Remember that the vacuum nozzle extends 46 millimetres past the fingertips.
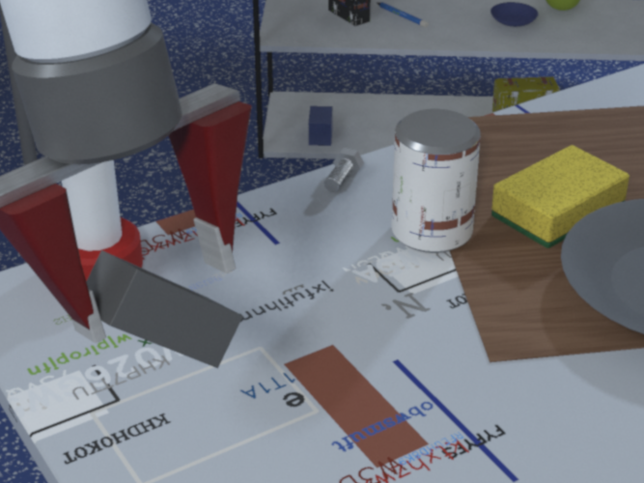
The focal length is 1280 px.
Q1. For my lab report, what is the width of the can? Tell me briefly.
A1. roughly 72 millimetres

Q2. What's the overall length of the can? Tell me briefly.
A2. It's about 126 millimetres long.

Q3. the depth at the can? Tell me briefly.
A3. That's 1098 millimetres.

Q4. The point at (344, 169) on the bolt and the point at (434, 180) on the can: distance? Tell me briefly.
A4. It comes to 153 millimetres.

